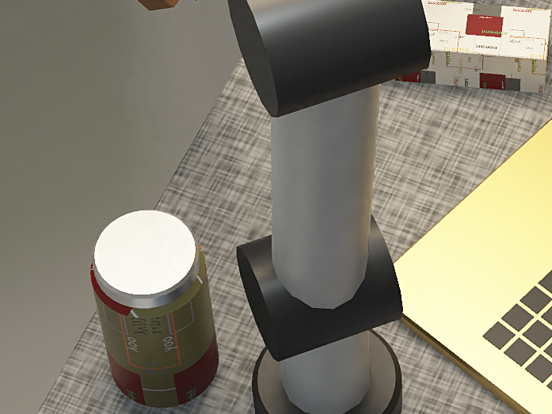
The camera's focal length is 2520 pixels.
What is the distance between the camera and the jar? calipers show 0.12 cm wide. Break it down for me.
0.12 cm can't be right, so I'll go by the picture.
Physical size: about 7.1 cm
Edge pixels: (99, 317), (210, 300)
Size in pixels = sqrt((210 - 99)^2 + (317 - 300)^2) = 112 px
Distance = focal length * physical size / size in pixels = 2520 * 7.1 / 112 = 159.8 cm
